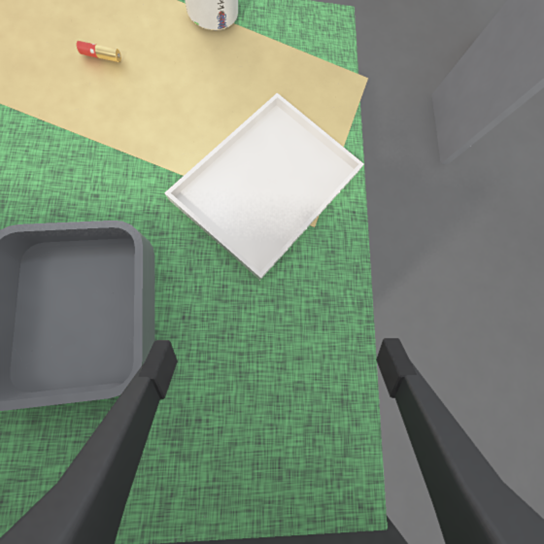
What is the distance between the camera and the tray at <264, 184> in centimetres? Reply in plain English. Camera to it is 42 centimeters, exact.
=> The distance from the camera to the tray at <264, 184> is 42 centimetres.
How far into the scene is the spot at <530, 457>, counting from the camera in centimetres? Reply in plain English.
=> Seen from the camera, the spot at <530, 457> lies at a depth of 130.1 centimetres.
